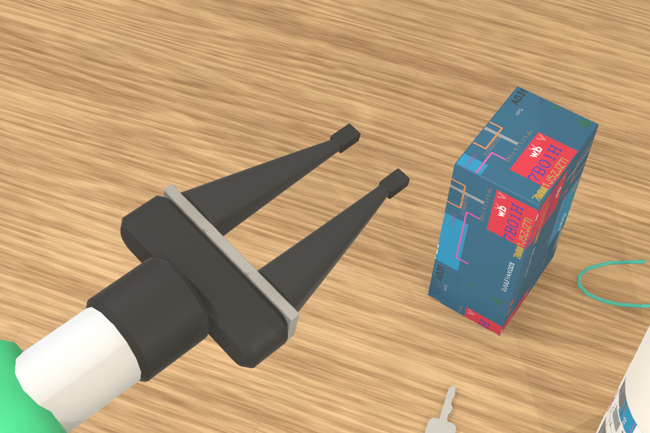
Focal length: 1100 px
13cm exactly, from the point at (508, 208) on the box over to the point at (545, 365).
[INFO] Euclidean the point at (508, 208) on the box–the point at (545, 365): 13cm.
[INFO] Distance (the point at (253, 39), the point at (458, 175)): 31cm.
